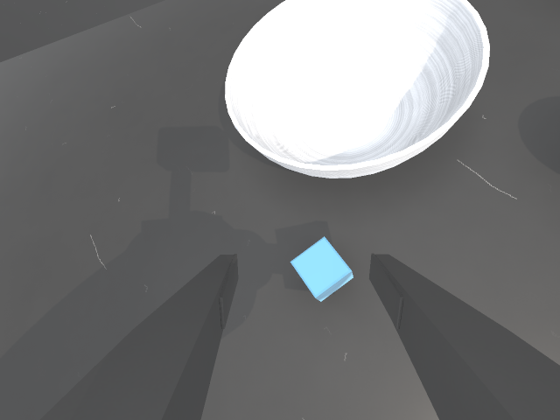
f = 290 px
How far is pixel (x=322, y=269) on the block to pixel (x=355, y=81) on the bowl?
16.5 cm.
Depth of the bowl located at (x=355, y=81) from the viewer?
24.6 cm.
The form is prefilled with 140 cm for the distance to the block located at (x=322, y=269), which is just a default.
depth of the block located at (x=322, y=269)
17.3 cm.
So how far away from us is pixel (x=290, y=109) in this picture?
24.8 cm.
